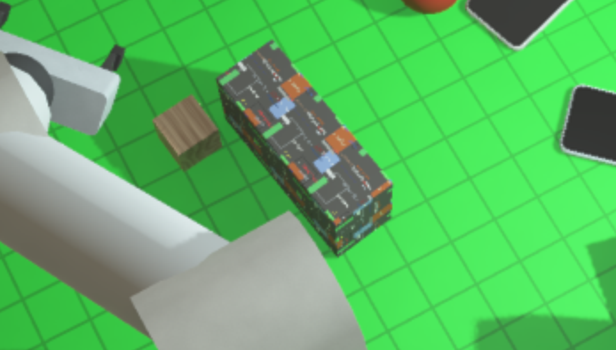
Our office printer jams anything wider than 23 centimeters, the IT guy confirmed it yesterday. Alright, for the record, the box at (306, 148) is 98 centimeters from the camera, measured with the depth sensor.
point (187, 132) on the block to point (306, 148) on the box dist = 9.9 centimeters
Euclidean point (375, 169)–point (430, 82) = 12.8 centimeters
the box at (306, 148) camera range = 98 centimeters
